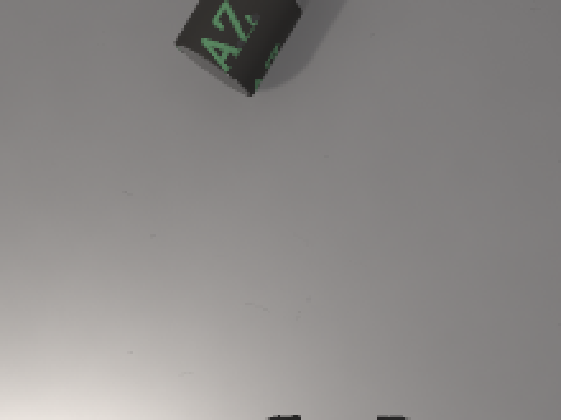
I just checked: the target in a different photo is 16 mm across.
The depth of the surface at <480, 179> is 241 mm.
